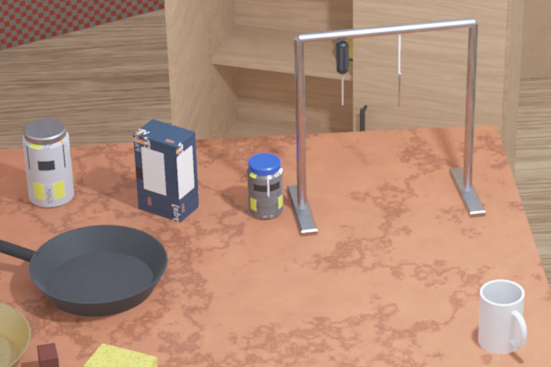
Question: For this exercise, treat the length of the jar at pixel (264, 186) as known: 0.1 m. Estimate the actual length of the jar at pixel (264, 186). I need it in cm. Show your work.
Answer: Physical size = 10.0 cm, as given
So the length is 10.0 cm.
